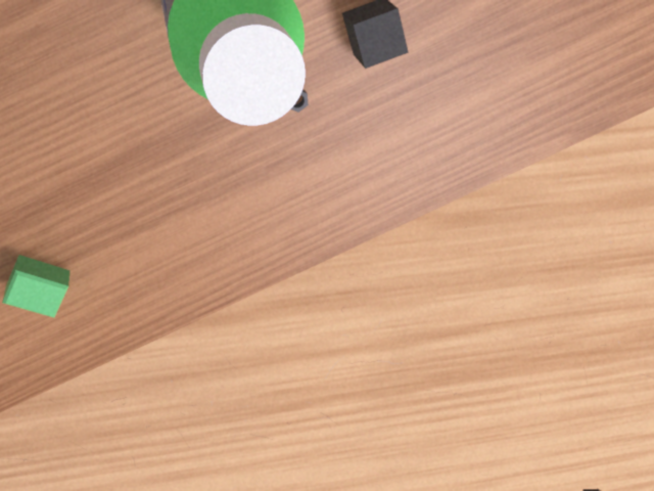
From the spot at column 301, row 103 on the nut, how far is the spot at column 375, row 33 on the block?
4.9cm

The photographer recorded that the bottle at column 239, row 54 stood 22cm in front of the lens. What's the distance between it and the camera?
22cm

